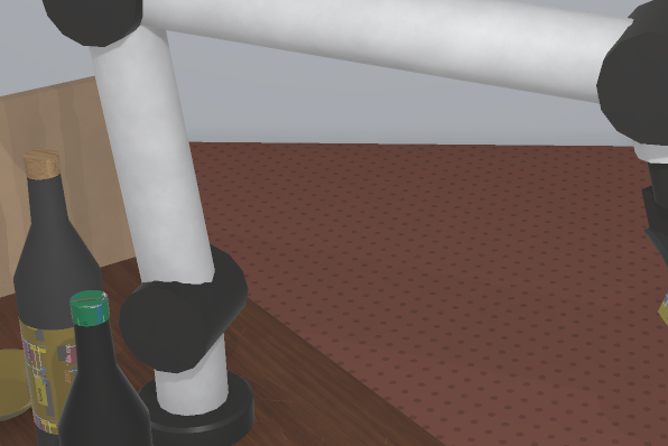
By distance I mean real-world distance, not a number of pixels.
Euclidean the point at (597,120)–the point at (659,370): 1.24 meters
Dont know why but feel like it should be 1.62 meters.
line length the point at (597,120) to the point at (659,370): 1.24 meters
